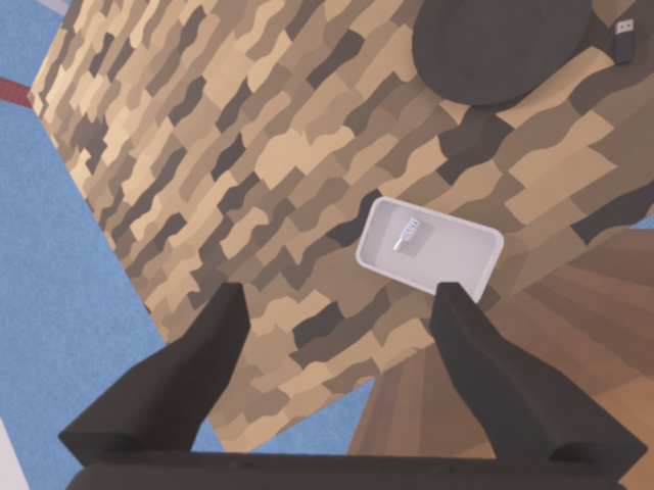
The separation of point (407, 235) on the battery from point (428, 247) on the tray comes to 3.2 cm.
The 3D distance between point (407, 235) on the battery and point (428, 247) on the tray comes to 3.2 cm.
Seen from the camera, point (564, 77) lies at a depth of 28.4 cm.
